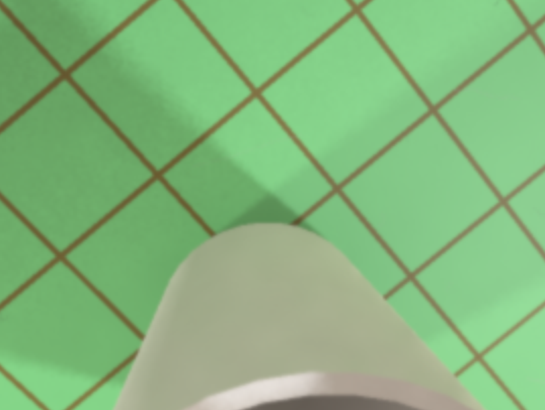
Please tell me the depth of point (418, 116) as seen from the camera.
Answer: ~21.7 cm
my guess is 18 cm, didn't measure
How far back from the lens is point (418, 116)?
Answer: ~21.7 cm
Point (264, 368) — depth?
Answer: ~11.9 cm
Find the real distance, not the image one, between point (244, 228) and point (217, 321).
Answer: ~7.1 cm
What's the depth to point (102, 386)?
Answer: ~22.8 cm
